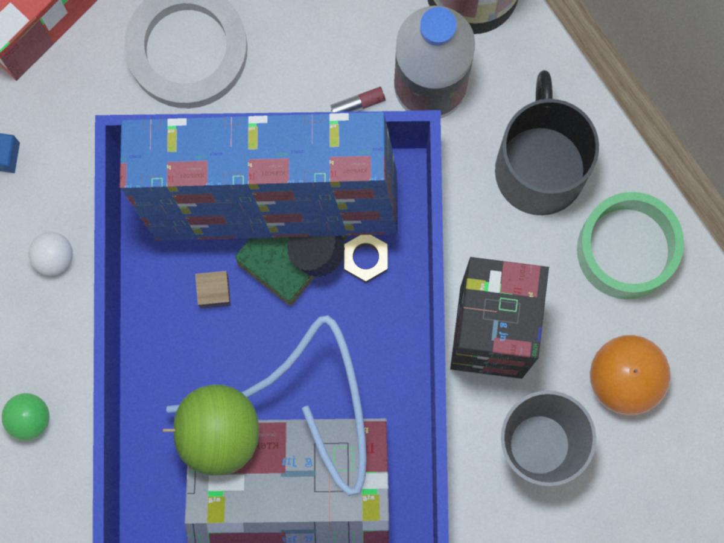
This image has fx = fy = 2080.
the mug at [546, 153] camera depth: 1.92 m
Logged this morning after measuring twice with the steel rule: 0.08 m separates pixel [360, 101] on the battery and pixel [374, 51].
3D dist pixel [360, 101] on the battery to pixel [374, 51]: 0.08 m
